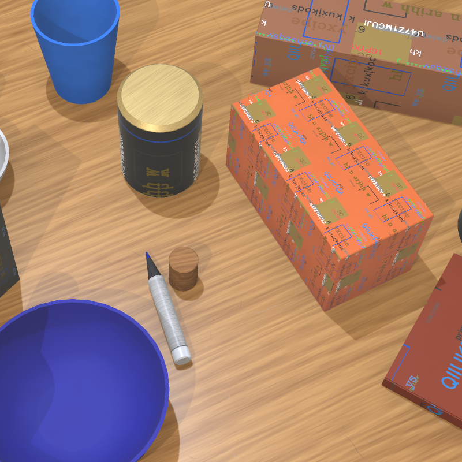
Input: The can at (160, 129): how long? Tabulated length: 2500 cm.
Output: About 12.4 cm, going by the photo. Is 2500 cm a typo?
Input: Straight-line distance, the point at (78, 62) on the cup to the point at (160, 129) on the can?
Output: Somewhere around 13.1 cm.
